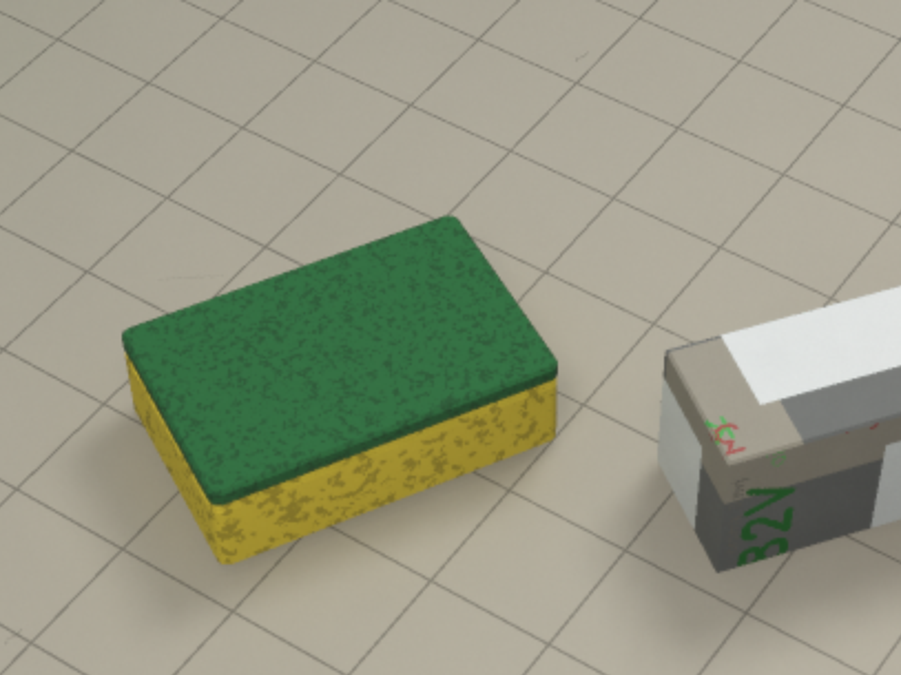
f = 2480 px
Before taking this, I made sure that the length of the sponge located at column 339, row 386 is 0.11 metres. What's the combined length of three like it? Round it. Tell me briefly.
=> That comes to 0.33 metres.
